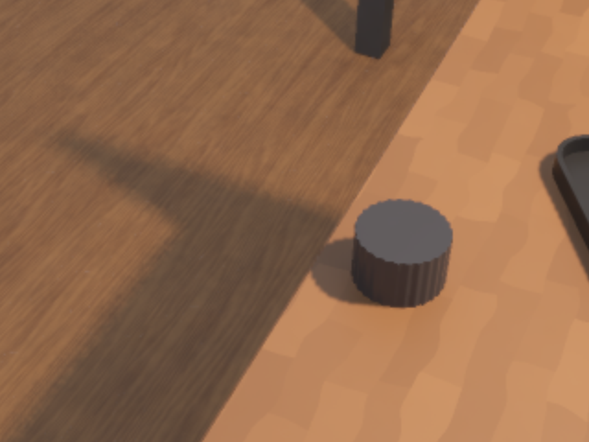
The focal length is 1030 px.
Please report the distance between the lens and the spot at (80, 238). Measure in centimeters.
164.8
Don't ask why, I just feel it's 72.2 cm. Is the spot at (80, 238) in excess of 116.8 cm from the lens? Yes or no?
yes
